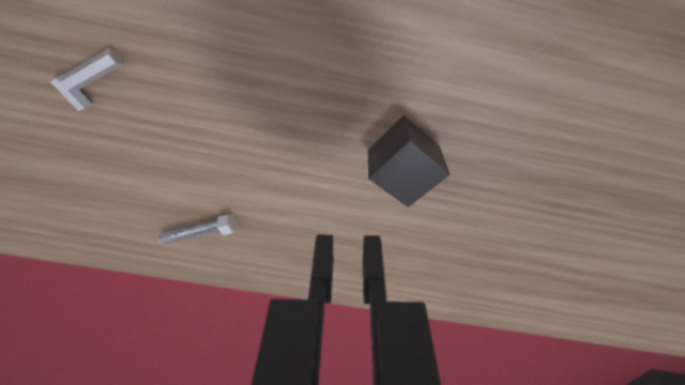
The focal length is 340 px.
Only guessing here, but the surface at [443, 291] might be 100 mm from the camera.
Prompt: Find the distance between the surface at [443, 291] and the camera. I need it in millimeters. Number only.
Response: 268

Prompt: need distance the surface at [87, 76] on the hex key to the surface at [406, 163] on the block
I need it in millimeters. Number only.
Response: 162

